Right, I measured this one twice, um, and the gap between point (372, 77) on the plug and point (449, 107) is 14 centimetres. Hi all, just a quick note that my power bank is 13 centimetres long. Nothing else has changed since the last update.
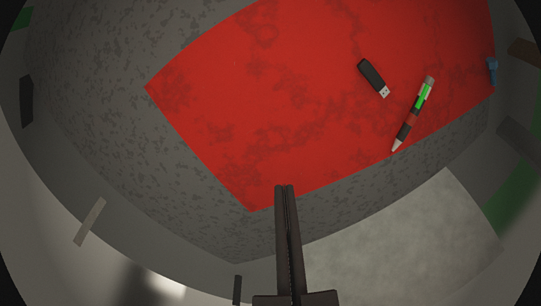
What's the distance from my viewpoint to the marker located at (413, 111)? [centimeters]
14 centimetres

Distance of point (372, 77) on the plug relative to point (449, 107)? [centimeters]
14 centimetres

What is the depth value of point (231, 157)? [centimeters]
18 centimetres

